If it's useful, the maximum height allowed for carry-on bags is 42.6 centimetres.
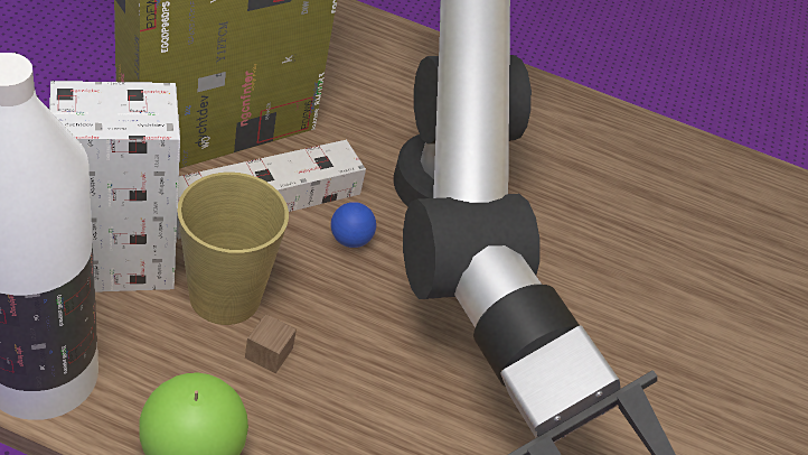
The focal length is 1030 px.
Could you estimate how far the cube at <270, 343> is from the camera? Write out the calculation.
Physical size ≈ 3.5 cm
Endpoints: (251, 333), (289, 353)
Size in pixels = √((289 - 251)² + (353 - 333)²) = 43 px
Distance from the camera = focal length × physical size / size in pixels = 1030 × 3.5 / 43 = 83.8 cm
